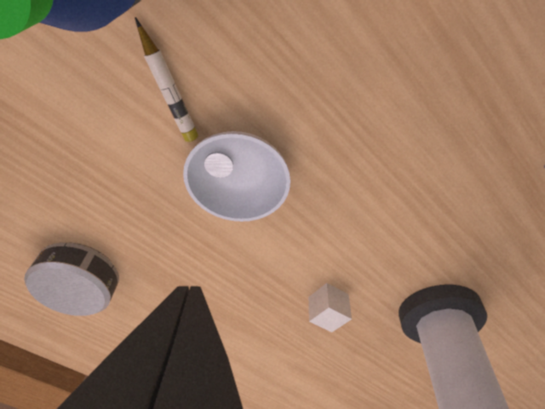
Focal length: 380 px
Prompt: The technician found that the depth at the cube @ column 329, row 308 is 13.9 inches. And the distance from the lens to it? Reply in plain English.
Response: 13.9 inches, as you mentioned.

